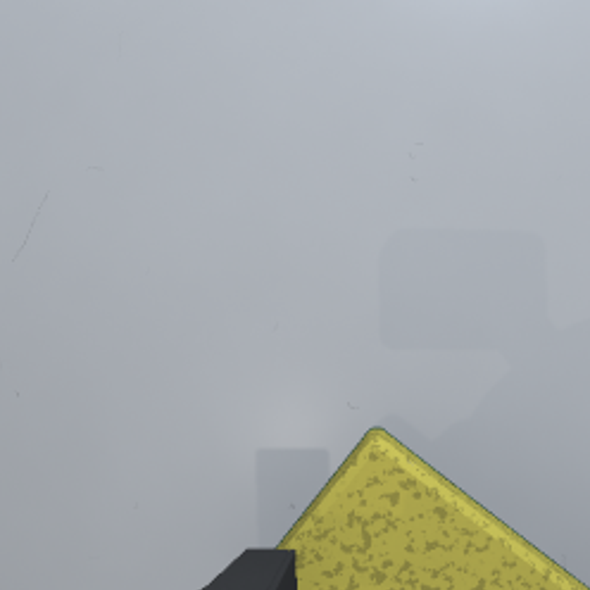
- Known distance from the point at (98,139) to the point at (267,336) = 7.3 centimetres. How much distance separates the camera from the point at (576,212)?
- Approx. 14.3 centimetres
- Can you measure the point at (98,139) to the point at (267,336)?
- 7.3 centimetres
